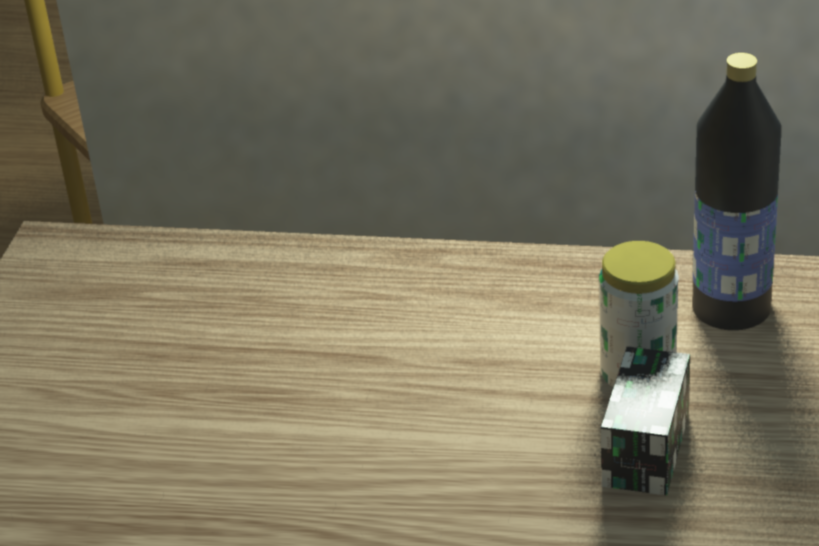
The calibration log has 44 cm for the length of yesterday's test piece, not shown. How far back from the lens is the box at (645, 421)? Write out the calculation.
Actual size ≈ 14.4 cm
Opposite edges: (635, 490), (654, 350)
Size in pixels = √((654 - 635)² + (490 - 350)²) = 141 px
Focal length ≈ 1820 px
Depth = focal length × actual size / size in pixels = 1820 × 14.4 / 141 = 185.9 cm
